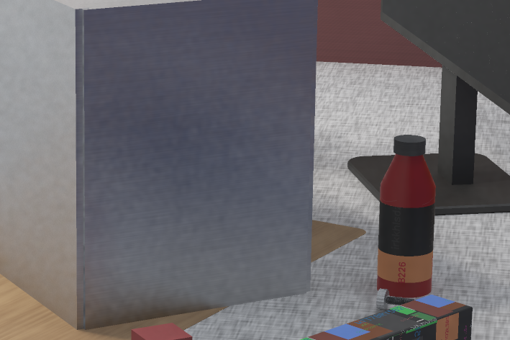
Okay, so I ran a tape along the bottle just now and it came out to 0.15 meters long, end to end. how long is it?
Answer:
0.15 meters.
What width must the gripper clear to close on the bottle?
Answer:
0.05 meters.
